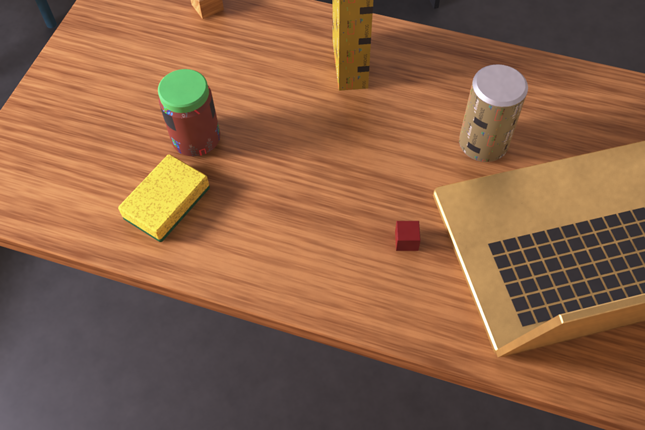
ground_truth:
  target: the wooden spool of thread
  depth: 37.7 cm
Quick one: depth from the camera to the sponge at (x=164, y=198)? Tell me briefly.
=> Roughly 92.6 cm from the viewpoint.
